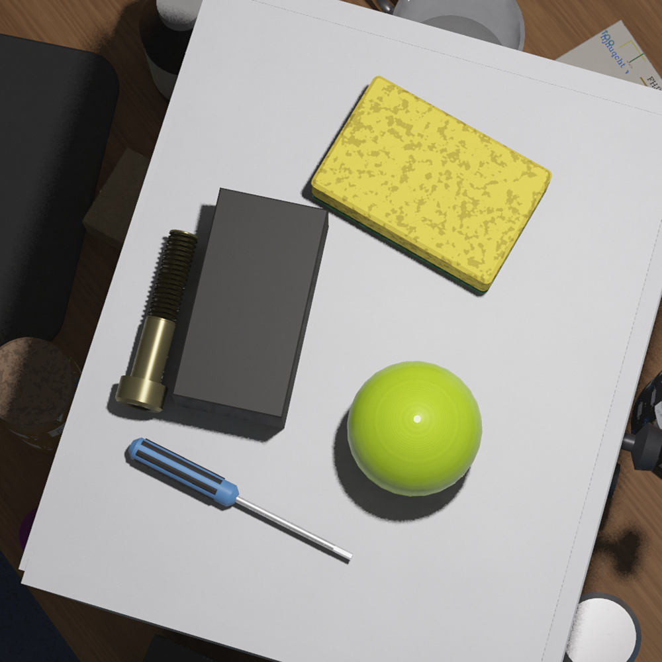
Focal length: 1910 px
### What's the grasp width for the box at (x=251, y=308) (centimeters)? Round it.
6 cm

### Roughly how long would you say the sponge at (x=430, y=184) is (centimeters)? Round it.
11 cm

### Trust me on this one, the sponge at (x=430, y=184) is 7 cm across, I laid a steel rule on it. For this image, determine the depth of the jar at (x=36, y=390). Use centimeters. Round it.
117 cm

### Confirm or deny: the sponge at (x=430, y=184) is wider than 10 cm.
no

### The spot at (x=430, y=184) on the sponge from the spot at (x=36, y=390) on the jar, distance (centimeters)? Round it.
33 cm

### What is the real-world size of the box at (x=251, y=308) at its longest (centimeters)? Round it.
11 cm

